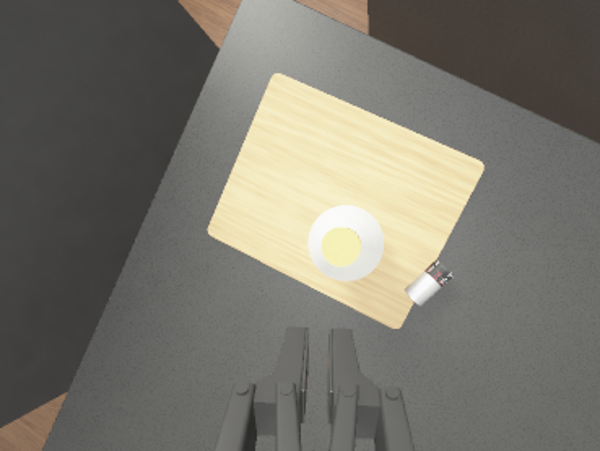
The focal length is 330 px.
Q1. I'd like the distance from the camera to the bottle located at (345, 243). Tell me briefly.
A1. The depth is 0.244 m.

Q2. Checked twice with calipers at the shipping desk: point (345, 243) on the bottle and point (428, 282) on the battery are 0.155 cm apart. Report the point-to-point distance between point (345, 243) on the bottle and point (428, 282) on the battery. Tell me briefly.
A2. 0.155 cm can't be right. It looks like about 0.155 m.

